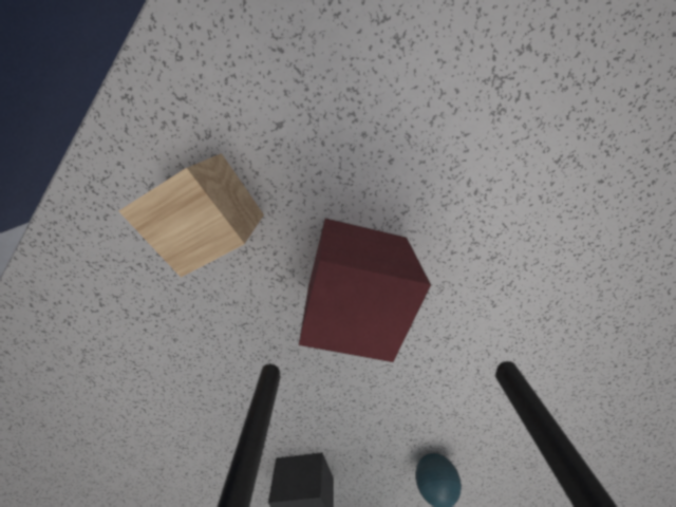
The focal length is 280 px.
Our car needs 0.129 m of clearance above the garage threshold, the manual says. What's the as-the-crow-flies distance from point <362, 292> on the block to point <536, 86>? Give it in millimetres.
133 mm
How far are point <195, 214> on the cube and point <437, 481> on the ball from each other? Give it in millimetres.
306 mm
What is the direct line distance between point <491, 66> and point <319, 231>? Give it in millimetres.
121 mm
